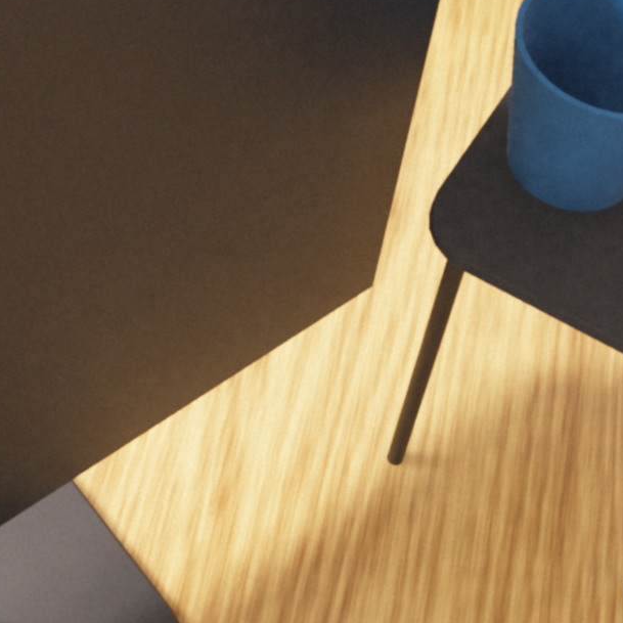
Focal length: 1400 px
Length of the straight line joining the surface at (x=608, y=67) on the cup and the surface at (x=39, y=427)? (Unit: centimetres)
~29.7 centimeters
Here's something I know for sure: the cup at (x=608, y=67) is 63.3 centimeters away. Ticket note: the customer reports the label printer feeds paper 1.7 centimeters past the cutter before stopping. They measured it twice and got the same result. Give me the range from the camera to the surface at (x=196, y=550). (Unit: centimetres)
~77.6 centimeters
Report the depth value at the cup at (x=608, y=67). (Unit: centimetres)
63.3 centimeters
